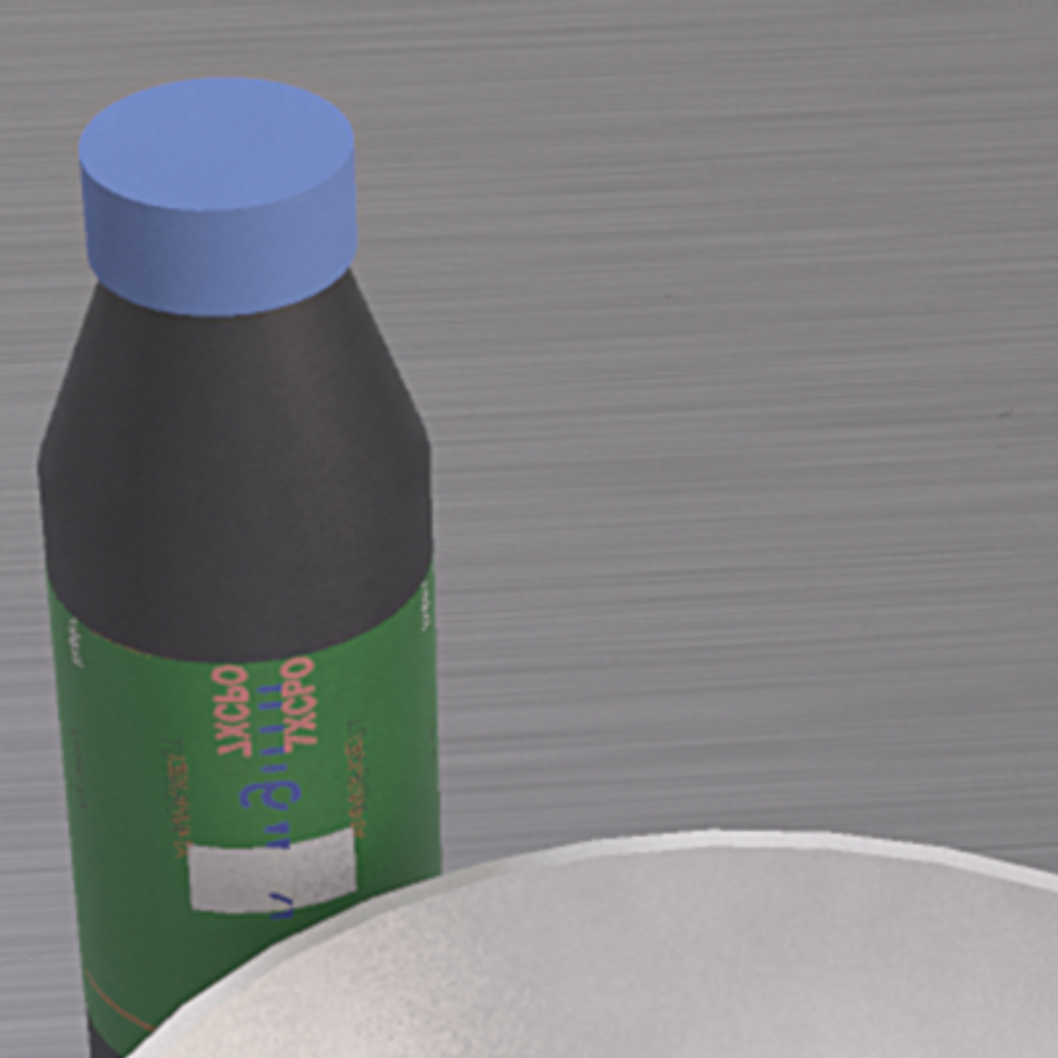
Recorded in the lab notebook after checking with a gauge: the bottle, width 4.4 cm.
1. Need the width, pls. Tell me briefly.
4.4 cm
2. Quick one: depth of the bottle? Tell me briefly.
The camera is 45.8 cm from the bottle.
